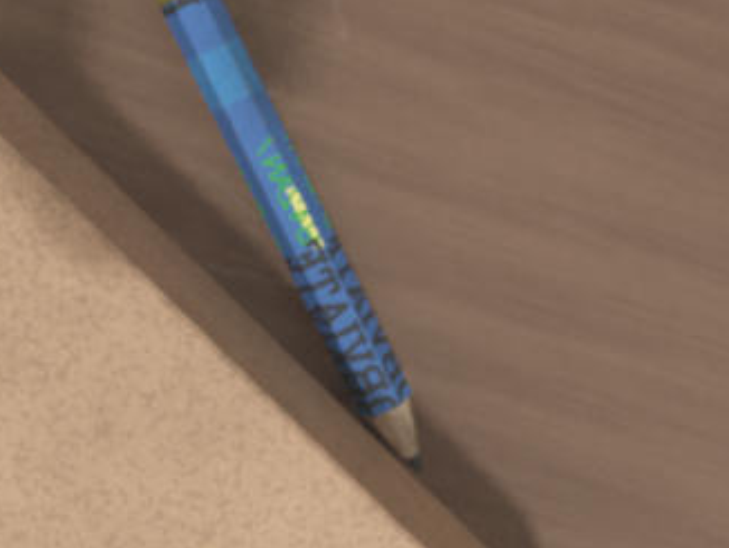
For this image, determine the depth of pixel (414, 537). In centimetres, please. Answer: Approximately 20.2 centimetres
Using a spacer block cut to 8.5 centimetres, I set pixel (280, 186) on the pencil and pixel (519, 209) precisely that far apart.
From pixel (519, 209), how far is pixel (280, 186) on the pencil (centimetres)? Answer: 8.5 centimetres
